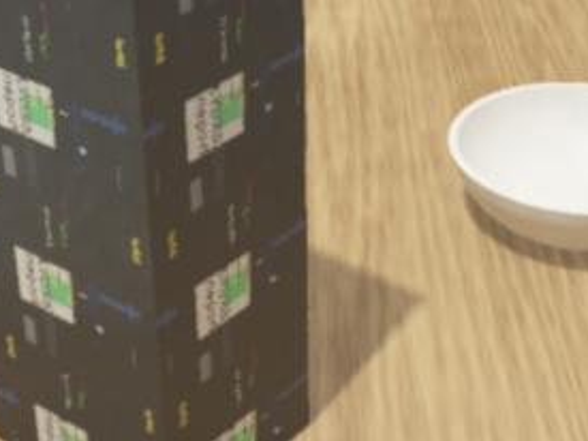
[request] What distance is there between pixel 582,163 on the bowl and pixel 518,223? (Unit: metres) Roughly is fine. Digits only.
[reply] 0.08
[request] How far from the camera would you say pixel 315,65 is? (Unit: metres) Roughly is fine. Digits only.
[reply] 0.7
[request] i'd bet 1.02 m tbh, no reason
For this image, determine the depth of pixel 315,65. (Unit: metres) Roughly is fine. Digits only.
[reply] 0.7
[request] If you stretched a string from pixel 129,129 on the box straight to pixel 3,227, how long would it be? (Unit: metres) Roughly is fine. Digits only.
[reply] 0.07
